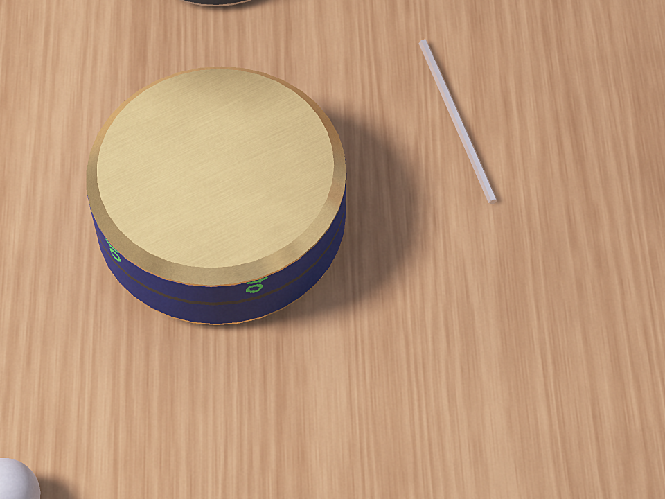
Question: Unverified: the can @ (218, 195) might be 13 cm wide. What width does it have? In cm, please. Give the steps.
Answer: Depth ≈ 52.0 cm
Edge pixels: (87, 195), (346, 195)
Size in the image = 346 - 87 = 259 px
Focal length ≈ 1610 px
Actual size = depth · size in the image / focal length = 52.0 · 259 / 1610 = 8.4 cm
